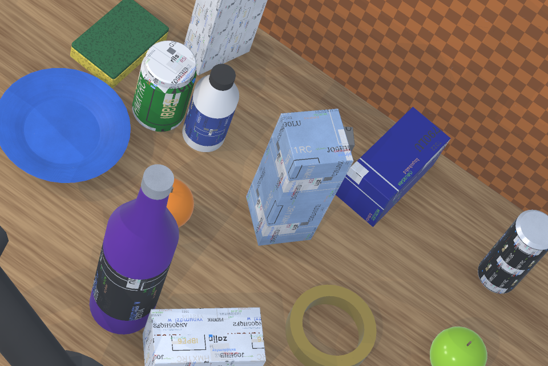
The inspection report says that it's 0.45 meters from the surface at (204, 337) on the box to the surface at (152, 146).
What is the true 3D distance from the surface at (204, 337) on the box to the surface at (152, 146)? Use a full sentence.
Between the surface at (204, 337) on the box and the surface at (152, 146), the distance is 0.45 meters.
